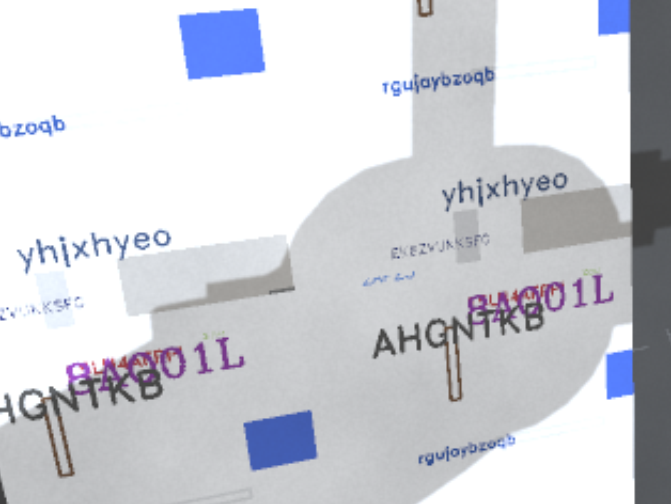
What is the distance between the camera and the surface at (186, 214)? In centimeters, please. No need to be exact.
18 cm.
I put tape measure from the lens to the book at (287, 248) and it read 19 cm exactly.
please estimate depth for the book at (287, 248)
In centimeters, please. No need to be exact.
19 cm.
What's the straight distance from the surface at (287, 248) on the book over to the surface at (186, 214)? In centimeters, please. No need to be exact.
2 cm.
